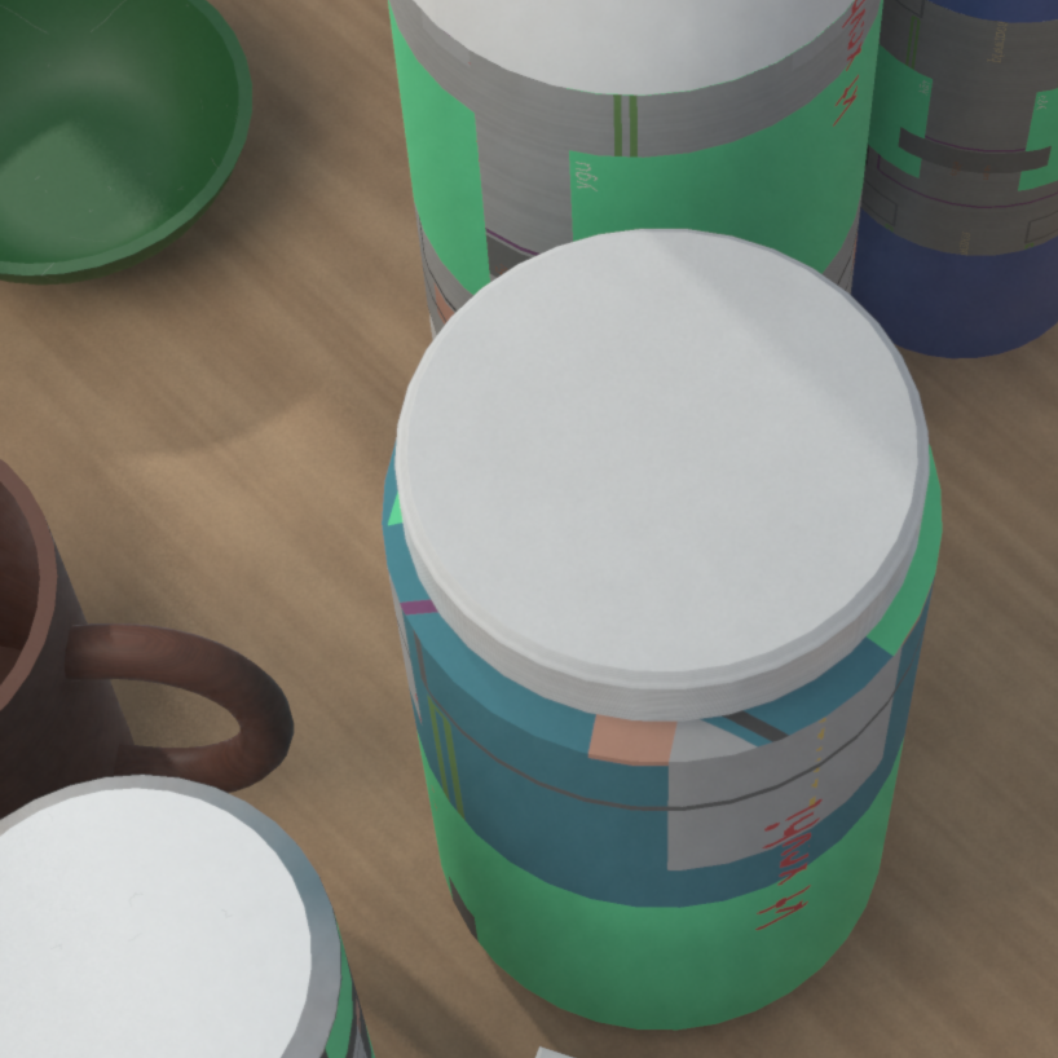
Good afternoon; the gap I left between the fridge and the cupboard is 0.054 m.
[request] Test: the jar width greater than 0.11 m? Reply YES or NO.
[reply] NO
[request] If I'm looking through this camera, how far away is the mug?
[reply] about 0.506 m
